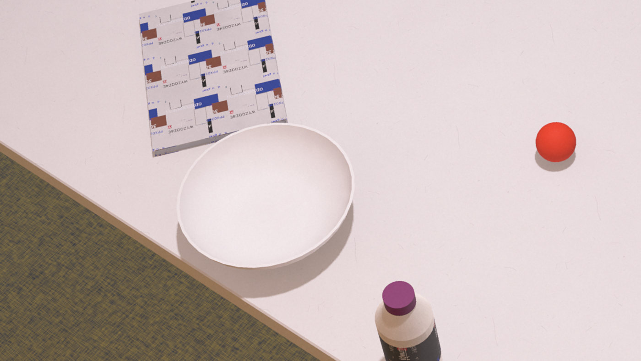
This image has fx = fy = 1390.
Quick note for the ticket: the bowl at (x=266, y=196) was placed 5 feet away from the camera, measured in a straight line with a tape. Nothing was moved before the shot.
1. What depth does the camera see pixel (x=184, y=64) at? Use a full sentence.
Pixel (x=184, y=64) is at a depth of 5.5 feet.
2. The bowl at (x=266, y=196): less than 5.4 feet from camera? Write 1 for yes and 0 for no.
1
